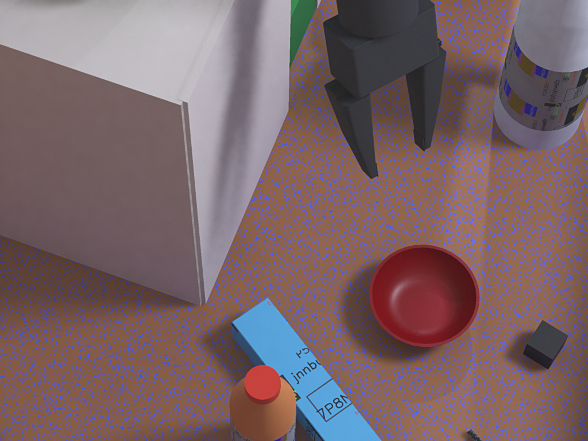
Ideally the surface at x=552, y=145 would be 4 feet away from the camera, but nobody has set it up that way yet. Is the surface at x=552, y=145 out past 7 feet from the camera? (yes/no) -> No
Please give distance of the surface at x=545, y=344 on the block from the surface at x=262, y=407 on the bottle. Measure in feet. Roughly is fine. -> 1 foot
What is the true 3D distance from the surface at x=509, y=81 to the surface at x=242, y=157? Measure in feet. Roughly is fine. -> 1 foot
